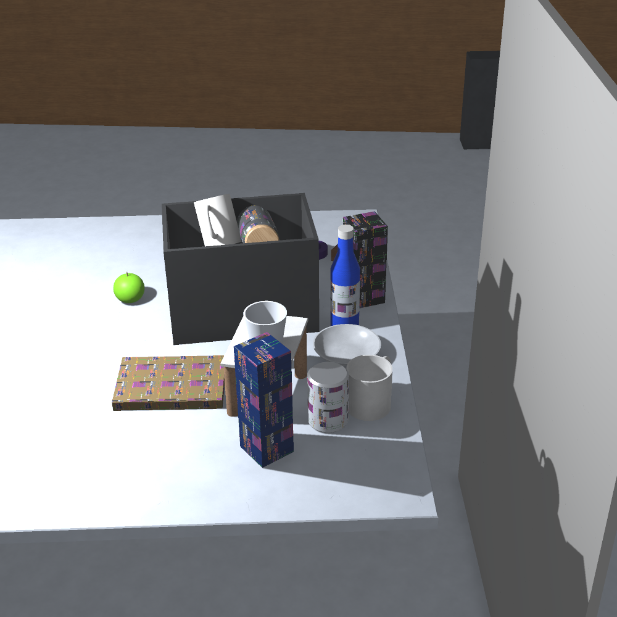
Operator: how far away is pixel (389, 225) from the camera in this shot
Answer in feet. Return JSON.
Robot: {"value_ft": 14}
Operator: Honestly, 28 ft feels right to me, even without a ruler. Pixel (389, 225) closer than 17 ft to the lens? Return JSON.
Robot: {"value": true}
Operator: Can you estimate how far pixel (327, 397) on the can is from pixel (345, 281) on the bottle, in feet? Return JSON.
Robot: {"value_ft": 1}
